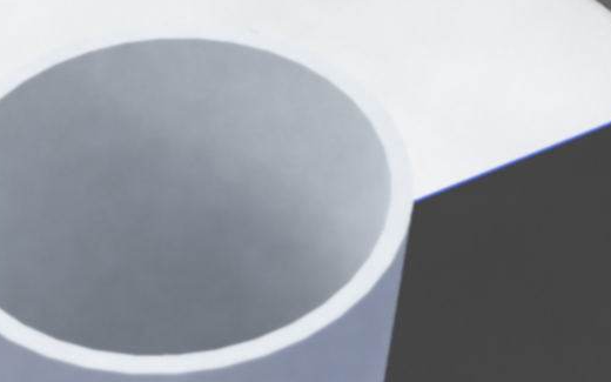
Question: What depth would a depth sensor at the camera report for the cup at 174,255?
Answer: 0.436 m

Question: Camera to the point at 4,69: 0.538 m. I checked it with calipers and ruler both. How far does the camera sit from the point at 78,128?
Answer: 0.416 m

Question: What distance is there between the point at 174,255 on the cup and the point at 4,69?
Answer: 0.114 m

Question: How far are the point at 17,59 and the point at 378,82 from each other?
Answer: 0.069 m

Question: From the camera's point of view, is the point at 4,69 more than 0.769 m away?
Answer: no

